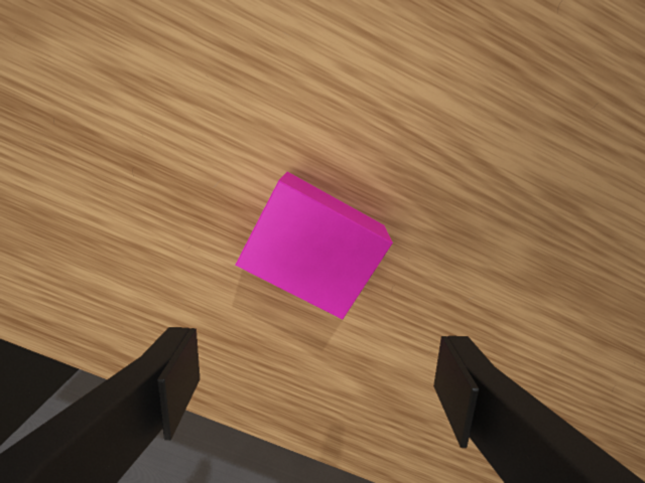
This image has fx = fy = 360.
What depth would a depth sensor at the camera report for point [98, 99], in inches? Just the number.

9.5

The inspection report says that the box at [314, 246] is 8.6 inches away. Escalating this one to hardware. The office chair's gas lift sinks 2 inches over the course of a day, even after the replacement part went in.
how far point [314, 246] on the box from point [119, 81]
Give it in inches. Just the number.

6.4

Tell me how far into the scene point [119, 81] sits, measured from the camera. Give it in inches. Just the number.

9.1

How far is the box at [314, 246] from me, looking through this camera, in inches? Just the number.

8.6

